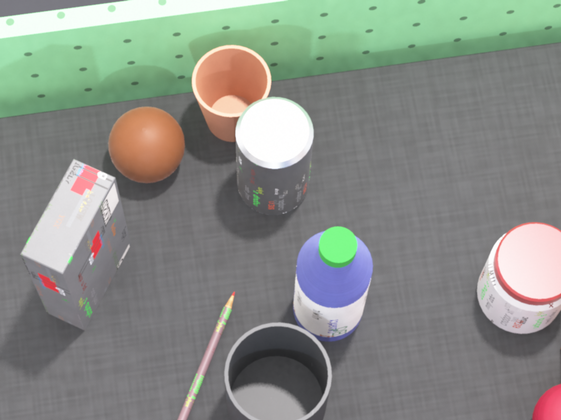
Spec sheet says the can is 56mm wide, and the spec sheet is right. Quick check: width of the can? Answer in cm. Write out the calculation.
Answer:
Real size: about 5.6 cm (from the question)
So the width is 5.6 cm.
